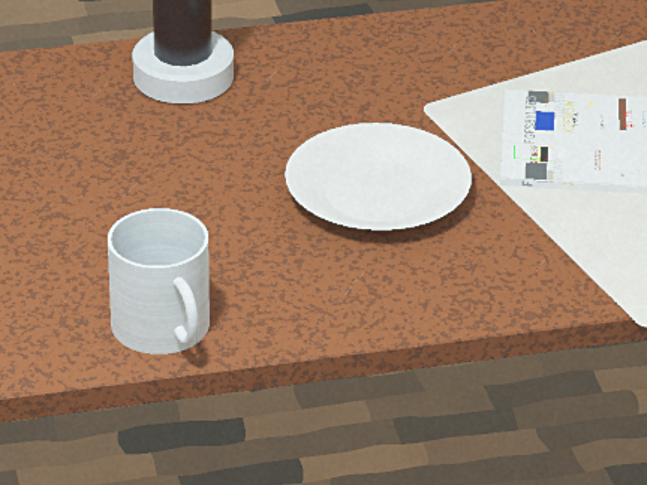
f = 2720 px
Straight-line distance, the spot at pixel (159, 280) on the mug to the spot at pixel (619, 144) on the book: 0.6 m.
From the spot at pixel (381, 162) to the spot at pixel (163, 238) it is 0.3 m.
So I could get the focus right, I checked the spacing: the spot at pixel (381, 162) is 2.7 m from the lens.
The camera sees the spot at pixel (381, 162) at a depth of 2.7 m.
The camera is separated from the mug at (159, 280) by 2.4 m.
